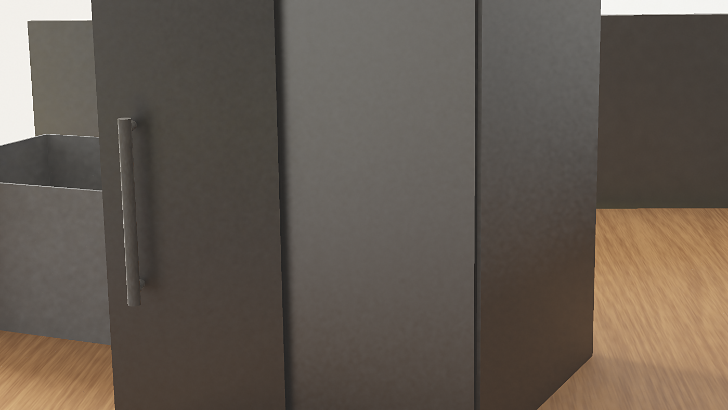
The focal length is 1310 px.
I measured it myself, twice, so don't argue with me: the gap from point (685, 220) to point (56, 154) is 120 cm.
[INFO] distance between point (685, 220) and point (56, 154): 120 cm
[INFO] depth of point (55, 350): 183.4 cm
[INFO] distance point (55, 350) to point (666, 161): 139.2 cm
